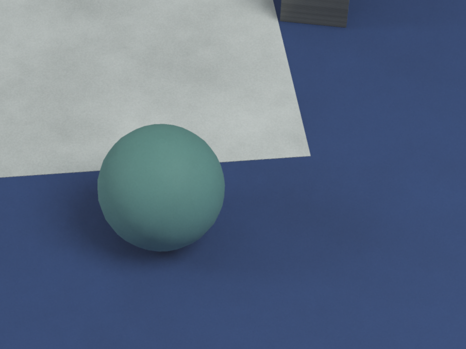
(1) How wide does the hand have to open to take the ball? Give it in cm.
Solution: 5.6cm
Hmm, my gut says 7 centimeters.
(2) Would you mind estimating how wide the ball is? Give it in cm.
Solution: 5.6cm
